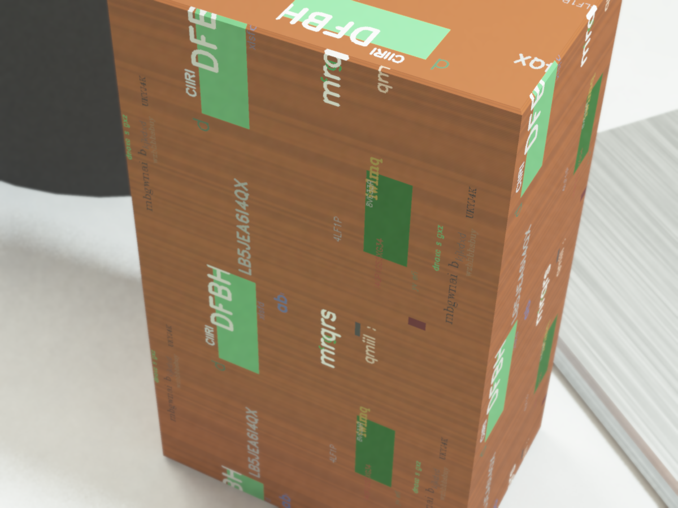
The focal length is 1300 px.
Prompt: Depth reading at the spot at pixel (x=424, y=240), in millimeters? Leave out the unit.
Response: 291

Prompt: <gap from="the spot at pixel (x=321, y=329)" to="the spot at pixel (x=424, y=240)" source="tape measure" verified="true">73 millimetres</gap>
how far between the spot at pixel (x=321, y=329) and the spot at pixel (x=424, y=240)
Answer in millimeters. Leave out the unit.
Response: 73

